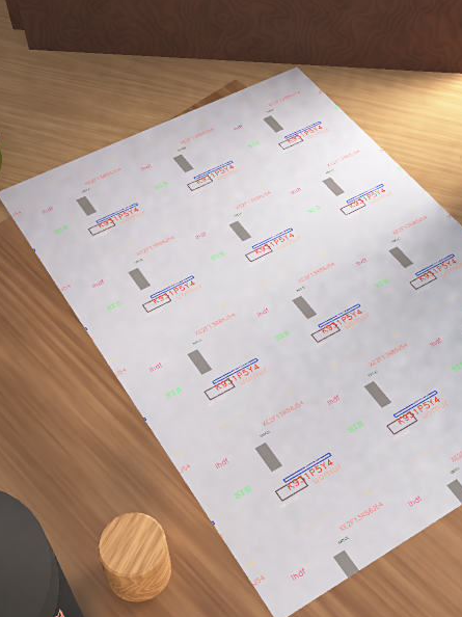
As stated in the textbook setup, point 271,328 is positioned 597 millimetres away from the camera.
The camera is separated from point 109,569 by 464 millimetres.
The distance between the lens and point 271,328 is 597 millimetres.
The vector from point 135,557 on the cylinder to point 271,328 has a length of 188 millimetres.
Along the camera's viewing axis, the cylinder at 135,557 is 467 millimetres out.
